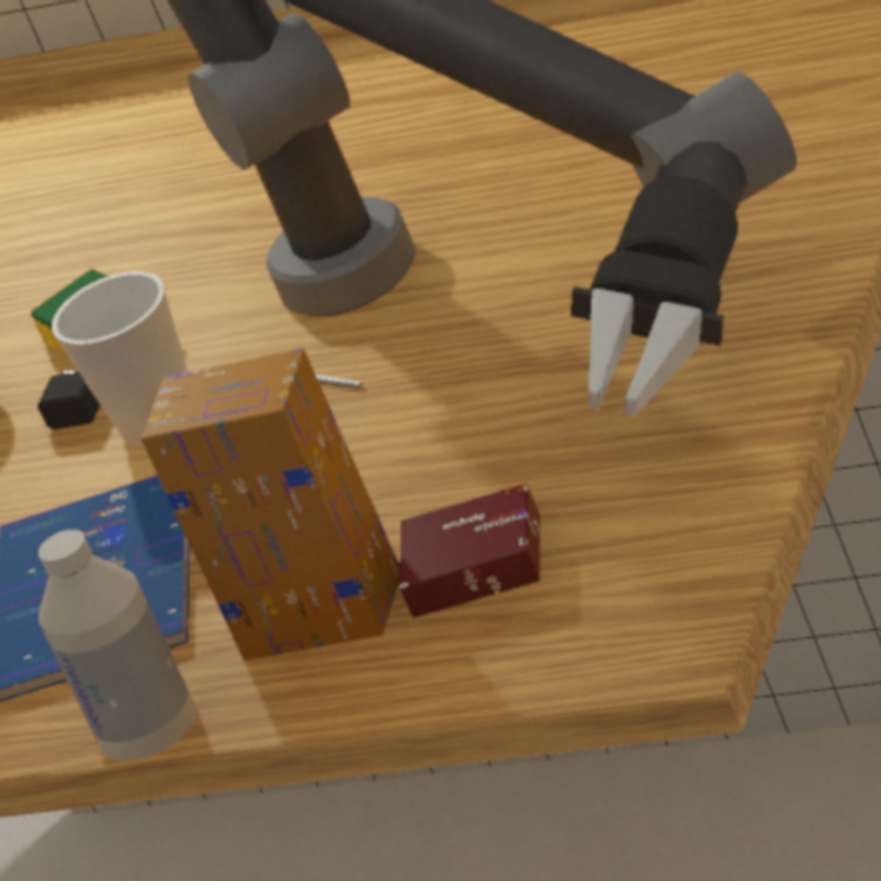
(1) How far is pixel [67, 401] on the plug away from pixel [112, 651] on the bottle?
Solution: 0.42 meters.
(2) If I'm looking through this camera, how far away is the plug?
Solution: 4.23 meters.
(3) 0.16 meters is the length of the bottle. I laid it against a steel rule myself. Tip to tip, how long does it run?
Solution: 0.16 meters.
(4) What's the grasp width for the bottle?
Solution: 0.07 meters.
